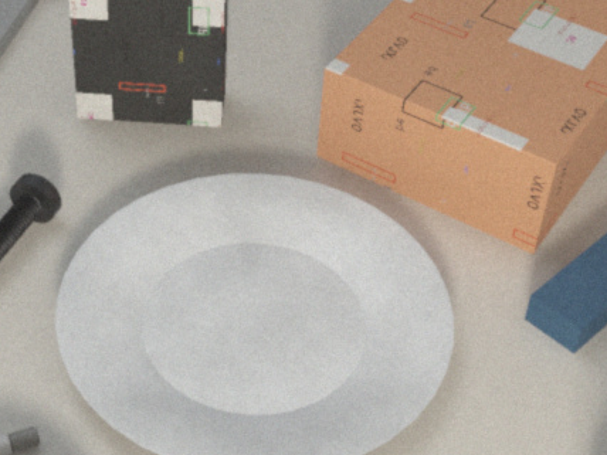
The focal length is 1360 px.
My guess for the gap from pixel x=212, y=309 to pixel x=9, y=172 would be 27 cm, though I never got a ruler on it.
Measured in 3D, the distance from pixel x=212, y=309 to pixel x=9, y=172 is 17 cm.
